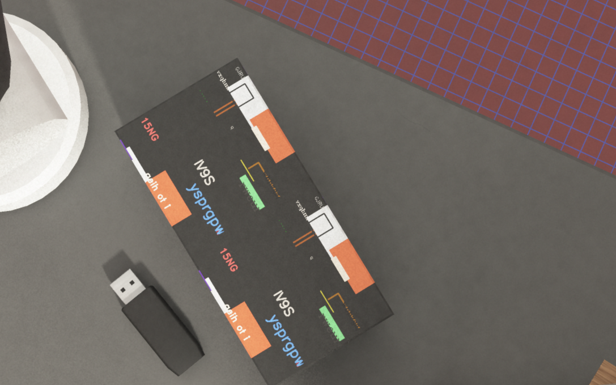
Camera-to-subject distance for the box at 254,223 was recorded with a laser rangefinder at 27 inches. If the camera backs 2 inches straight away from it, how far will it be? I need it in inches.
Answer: 29
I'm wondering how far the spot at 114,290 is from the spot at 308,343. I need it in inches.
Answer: 5
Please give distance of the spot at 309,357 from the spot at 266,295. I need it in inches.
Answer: 1.3
